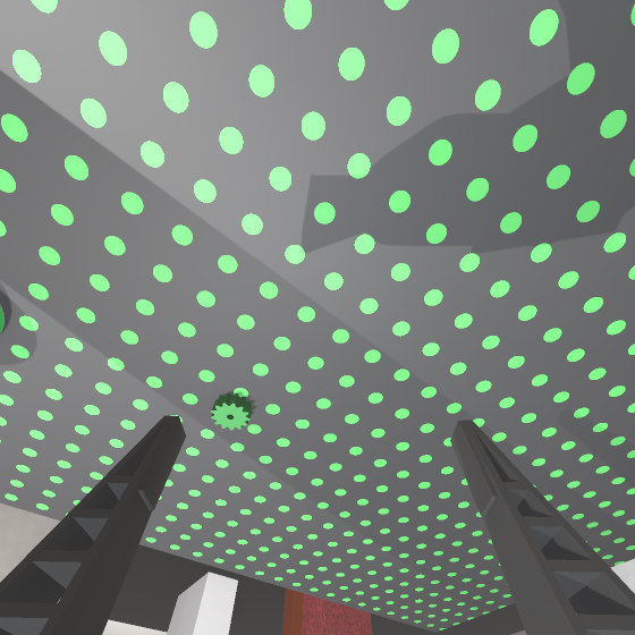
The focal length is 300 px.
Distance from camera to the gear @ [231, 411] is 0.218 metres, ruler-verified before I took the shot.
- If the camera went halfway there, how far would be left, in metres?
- 0.109 metres
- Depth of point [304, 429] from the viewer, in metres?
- roughly 0.243 metres
